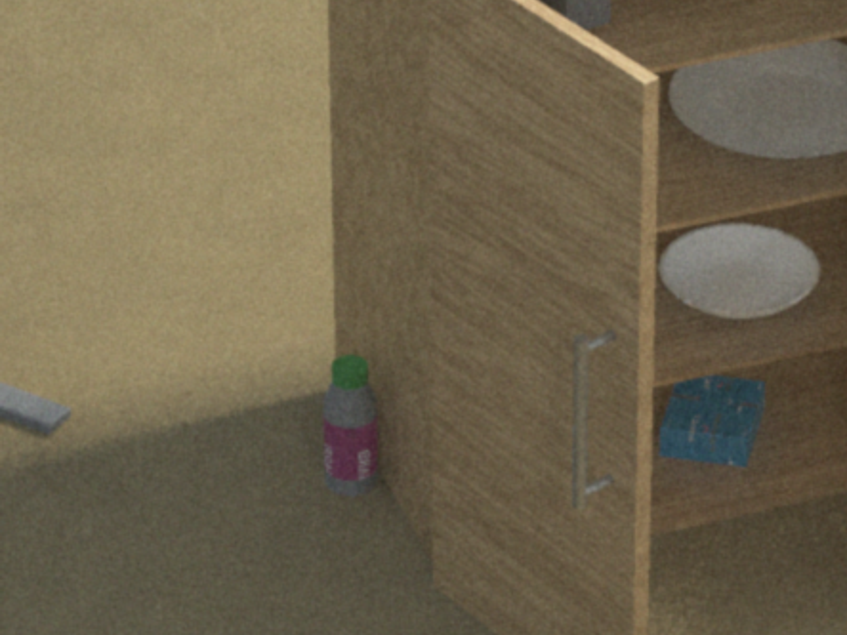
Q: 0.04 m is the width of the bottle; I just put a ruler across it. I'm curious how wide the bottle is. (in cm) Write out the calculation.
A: Actual span ~ 4.0 cm, as given
No estimate is needed, so the answer is 4.0 cm.
